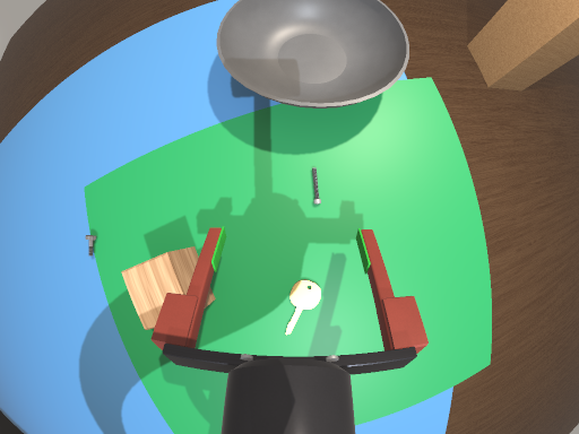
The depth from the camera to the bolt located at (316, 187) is 209 millimetres.
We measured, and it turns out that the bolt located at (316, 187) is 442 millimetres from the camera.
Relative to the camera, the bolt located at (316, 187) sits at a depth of 442 millimetres.
